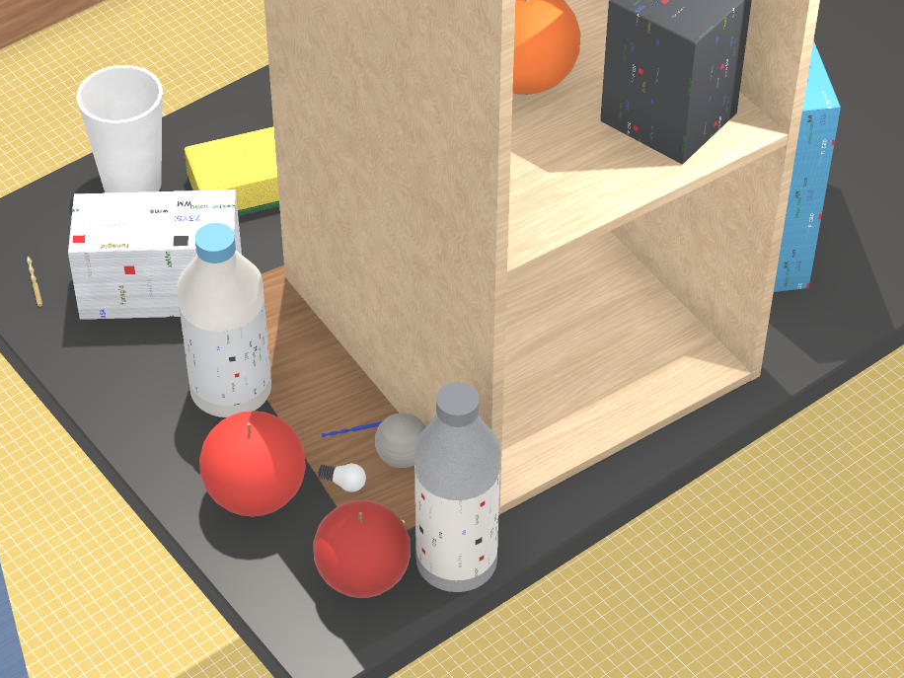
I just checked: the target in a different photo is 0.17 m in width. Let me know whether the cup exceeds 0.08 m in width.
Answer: Nope.
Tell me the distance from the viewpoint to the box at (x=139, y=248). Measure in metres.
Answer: 1.81 m.
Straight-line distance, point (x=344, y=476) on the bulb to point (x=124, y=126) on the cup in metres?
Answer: Straight line: 0.37 m.
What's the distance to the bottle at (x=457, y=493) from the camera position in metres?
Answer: 1.59 m, roughly.
